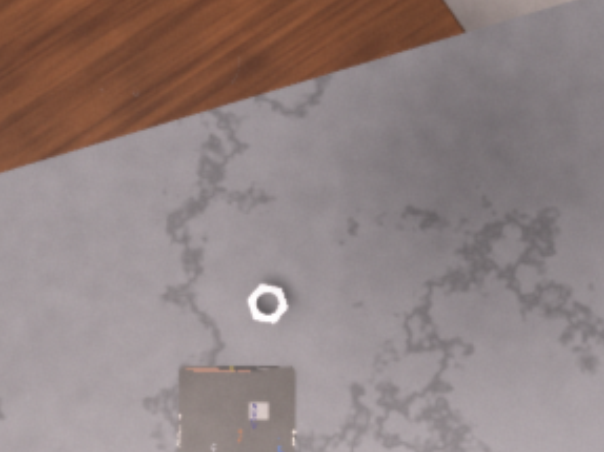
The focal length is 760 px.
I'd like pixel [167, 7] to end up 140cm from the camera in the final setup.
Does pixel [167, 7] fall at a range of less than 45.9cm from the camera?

yes

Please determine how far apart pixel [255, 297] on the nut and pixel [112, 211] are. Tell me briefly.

Straight-line distance, pixel [255, 297] on the nut to pixel [112, 211]: 7.9cm.

